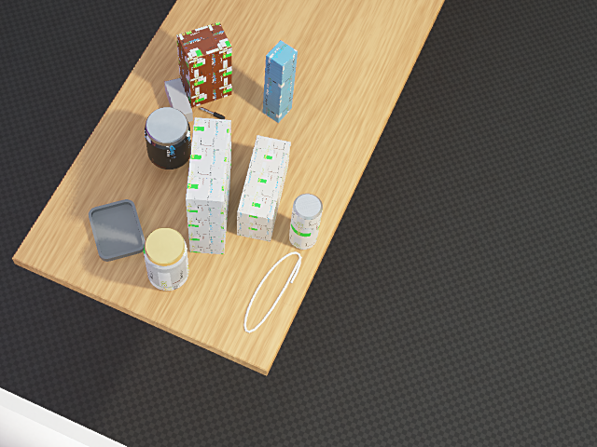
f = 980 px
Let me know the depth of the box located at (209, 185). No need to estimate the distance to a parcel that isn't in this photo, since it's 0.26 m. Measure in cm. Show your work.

Physical size ≈ 7.1 cm
Edges: (188, 184), (228, 187)
Apparent size = √((228 - 188)² + (187 - 184)²) = 40 px
Depth = focal length · physical size / apparent size = 980 · 7.1 / 40 = 173.9 cm
